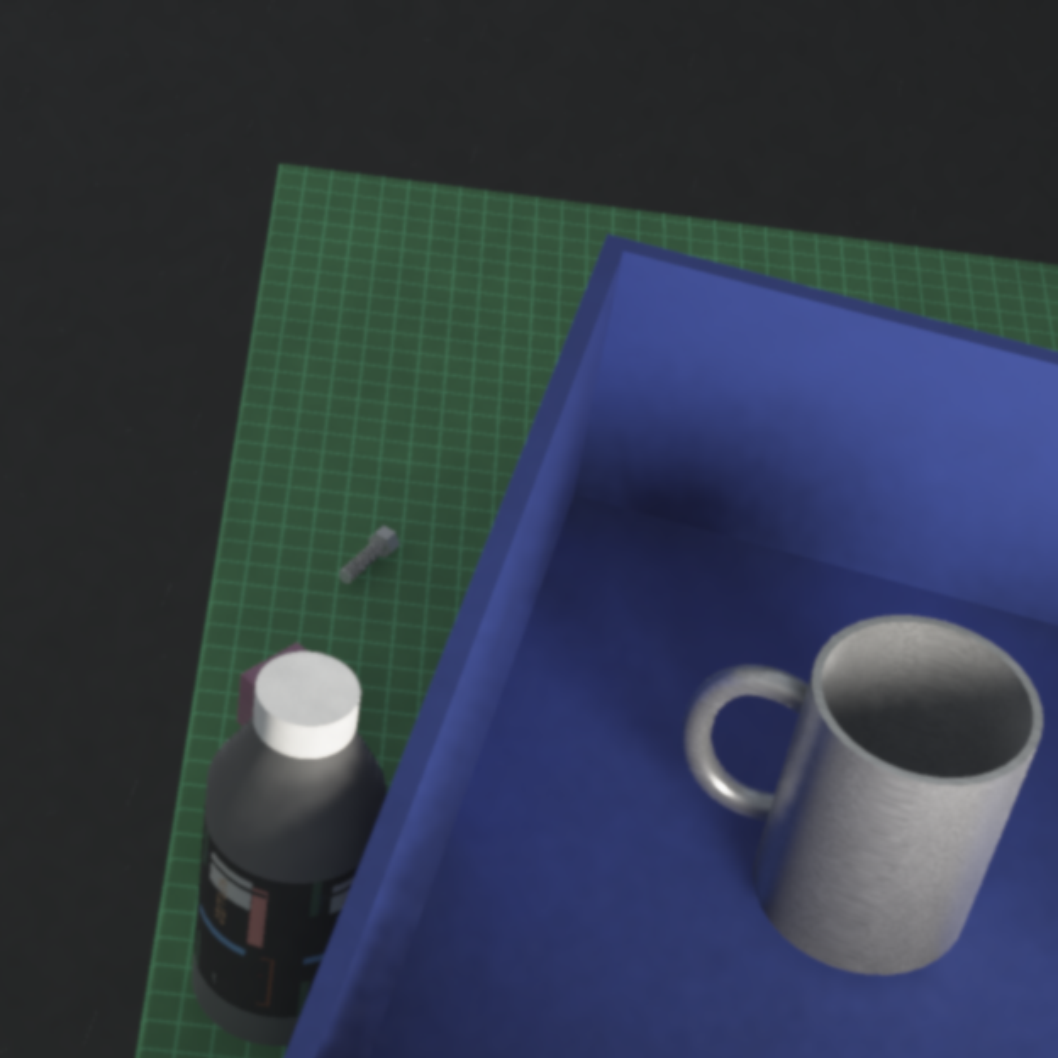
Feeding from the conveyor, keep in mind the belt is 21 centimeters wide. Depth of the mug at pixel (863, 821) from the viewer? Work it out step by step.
Real span ~ 10.7 cm
Opposite edges: (757, 852), (1040, 705)
Span in the image = sqrt((1040 - 757)**2 + (852 - 705)**2) = 319 px
Focal length ~ 2690 px
Depth = focal length * real span / span in the image = 2690 * 10.7 / 319 = 90.2 cm
